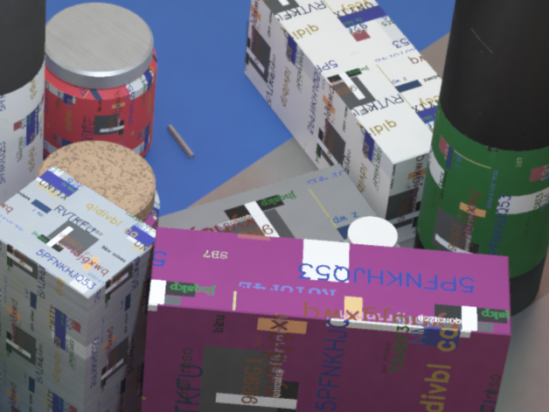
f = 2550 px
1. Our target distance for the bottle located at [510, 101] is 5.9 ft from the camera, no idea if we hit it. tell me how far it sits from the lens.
Looks like 5.1 ft.
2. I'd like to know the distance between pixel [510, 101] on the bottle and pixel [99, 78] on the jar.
I get 1 ft.
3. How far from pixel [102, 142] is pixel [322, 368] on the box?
Looks like 0.8 ft.
